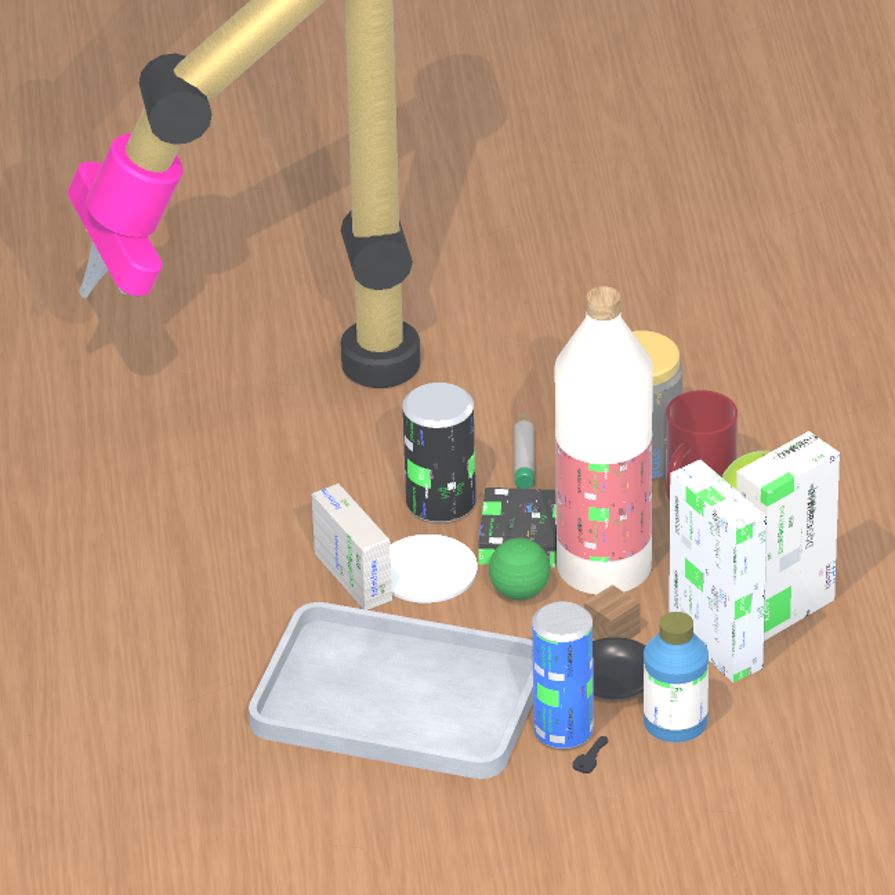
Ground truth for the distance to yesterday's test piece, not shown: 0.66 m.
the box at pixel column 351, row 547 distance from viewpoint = 4.52 m.
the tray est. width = 0.24 m.
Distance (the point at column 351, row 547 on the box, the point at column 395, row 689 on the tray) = 0.15 m.
